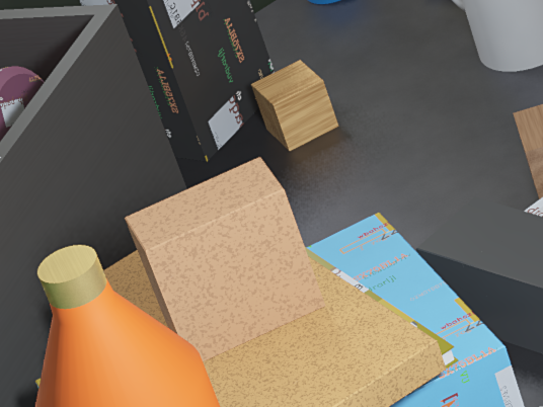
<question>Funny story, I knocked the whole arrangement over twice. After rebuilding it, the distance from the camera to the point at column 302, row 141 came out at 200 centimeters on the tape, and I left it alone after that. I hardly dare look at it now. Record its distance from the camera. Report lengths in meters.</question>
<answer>2 metres</answer>
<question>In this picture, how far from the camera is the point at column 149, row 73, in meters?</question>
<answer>2 metres</answer>
